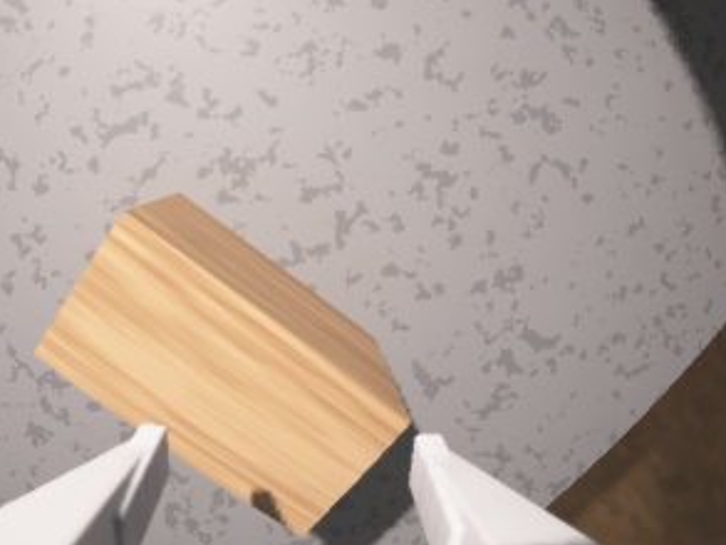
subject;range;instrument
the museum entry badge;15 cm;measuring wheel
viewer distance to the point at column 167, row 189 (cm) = 24
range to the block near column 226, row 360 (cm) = 17
